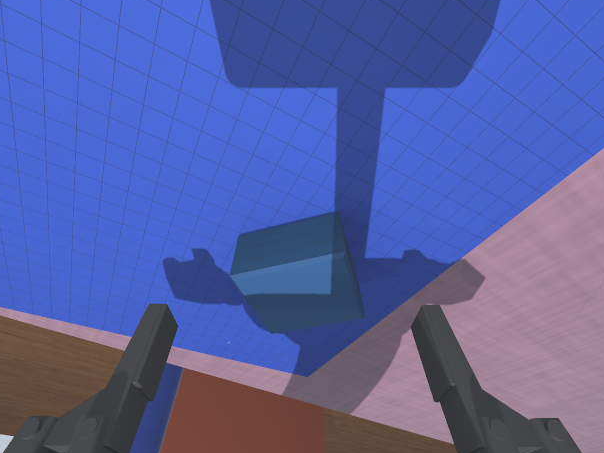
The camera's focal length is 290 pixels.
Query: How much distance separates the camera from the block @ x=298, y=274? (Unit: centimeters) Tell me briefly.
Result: Estimated at 11 centimeters.
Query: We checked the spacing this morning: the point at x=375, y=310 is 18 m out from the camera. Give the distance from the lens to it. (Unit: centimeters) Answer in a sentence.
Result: It looks closer to 18 centimeters, so I'd double-check that 18 m.
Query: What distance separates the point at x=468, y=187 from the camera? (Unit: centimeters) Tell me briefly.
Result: 12 centimeters.
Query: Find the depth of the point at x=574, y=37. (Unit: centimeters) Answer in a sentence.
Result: The camera is 9 centimeters from the point at x=574, y=37.
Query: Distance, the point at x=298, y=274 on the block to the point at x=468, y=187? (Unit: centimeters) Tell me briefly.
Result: About 8 centimeters apart.
